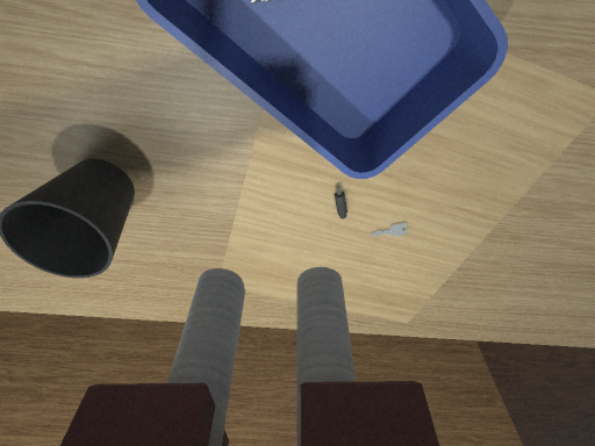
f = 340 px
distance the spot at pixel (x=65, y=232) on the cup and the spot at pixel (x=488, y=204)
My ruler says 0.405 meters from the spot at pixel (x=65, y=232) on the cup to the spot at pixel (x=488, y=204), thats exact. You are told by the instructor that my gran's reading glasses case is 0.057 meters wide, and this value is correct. 0.405 meters
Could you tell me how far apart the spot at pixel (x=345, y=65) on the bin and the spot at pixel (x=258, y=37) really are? About 0.067 meters
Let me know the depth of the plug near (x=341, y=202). About 0.325 meters
